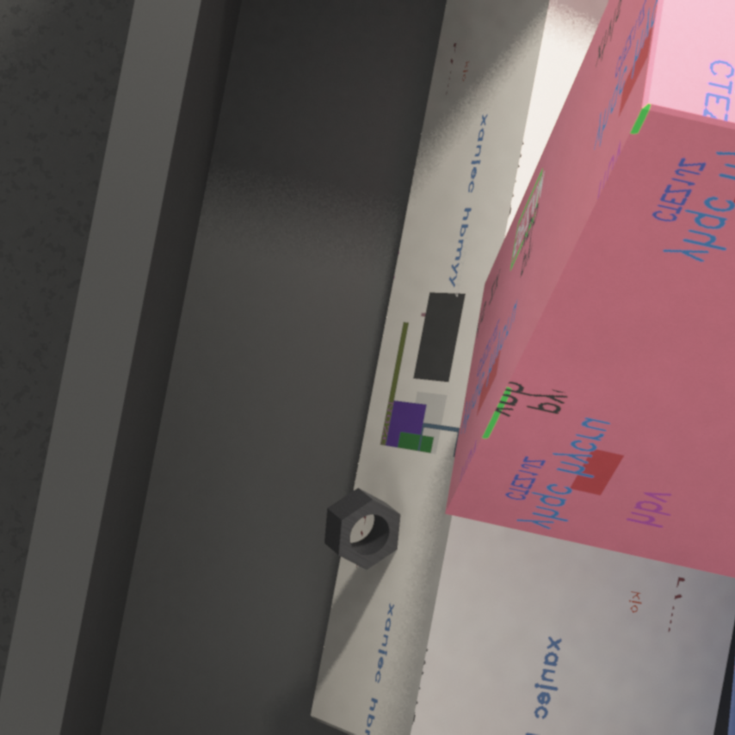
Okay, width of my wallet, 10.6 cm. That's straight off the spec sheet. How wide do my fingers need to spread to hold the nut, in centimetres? 2 cm.
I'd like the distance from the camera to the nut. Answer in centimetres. 79.1 cm.
